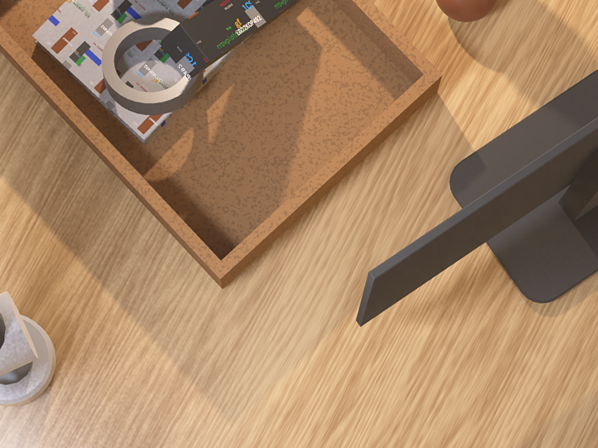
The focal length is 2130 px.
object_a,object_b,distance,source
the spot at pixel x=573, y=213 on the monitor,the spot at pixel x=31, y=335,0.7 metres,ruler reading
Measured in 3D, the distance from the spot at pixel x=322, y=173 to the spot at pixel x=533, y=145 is 0.3 metres.
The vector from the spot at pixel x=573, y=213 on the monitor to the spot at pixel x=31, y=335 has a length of 0.7 metres.
